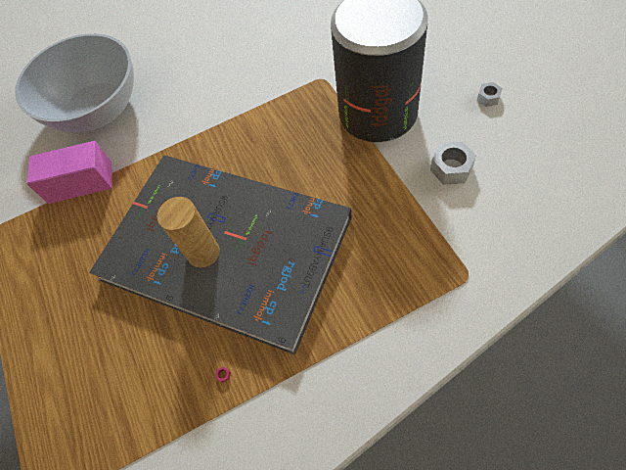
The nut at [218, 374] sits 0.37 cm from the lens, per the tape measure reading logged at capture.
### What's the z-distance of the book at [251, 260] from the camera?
~0.396 metres

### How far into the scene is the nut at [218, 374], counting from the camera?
It looks closer to 0.37 metres, so I'd double-check that 0.37 cm.

